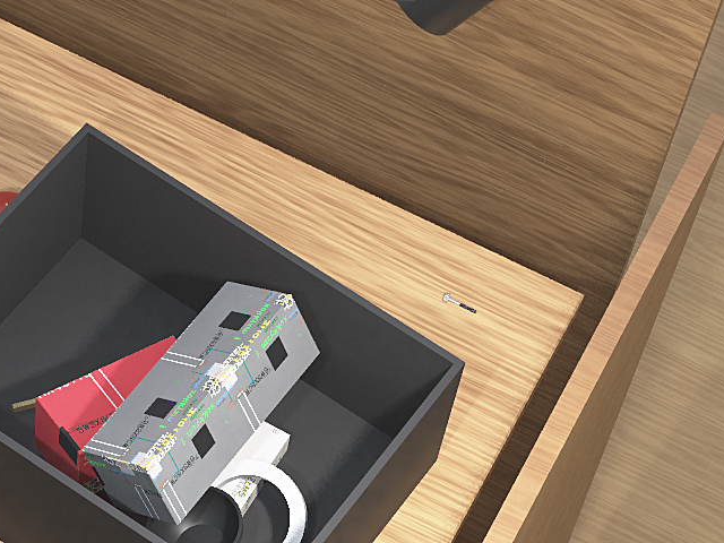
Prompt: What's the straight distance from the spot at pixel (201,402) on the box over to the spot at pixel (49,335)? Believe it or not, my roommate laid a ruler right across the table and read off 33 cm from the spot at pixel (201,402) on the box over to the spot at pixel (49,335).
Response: 33 cm.

